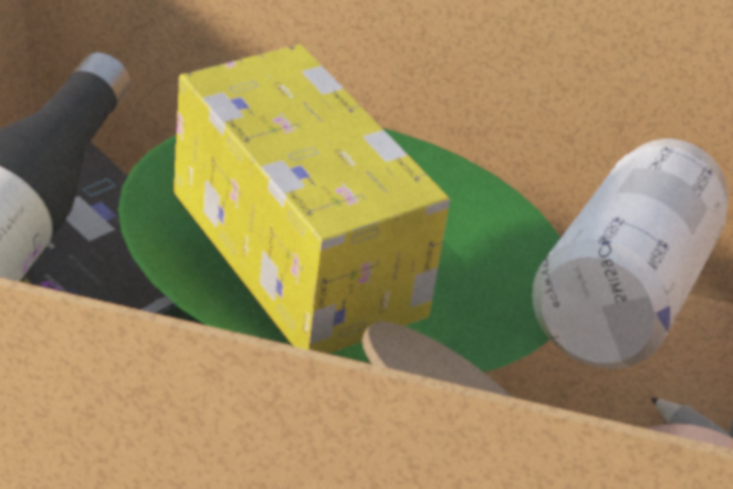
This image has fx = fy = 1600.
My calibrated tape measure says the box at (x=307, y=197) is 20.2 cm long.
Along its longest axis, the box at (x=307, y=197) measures 20.2 cm.
